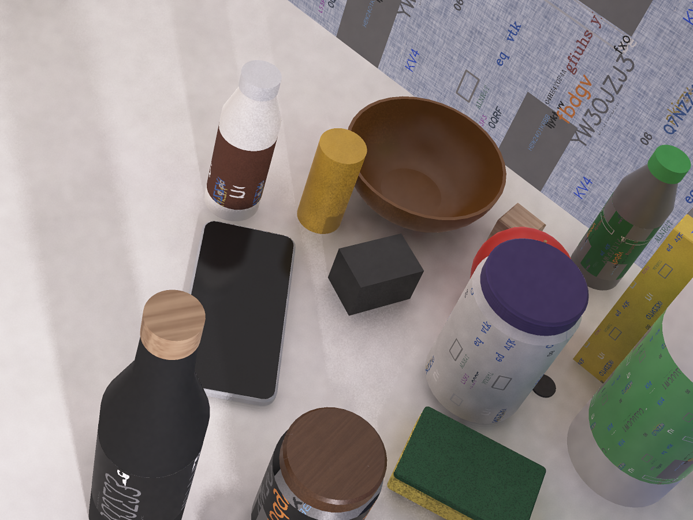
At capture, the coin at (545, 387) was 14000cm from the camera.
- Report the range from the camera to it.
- 14000cm can't be right. It looks like about 81cm.
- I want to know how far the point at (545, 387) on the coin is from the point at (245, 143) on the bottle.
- About 30cm
